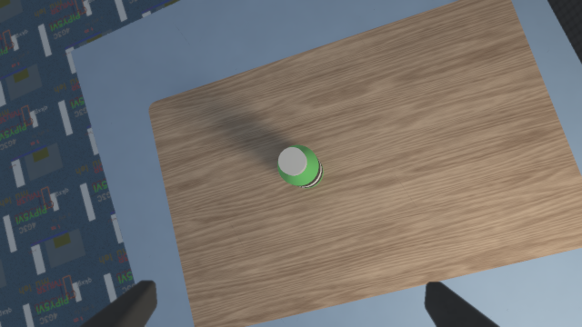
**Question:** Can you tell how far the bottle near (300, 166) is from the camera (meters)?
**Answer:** 0.376

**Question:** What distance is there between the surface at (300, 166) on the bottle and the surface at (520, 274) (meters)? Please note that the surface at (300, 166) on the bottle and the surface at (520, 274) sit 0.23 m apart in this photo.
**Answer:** 0.23

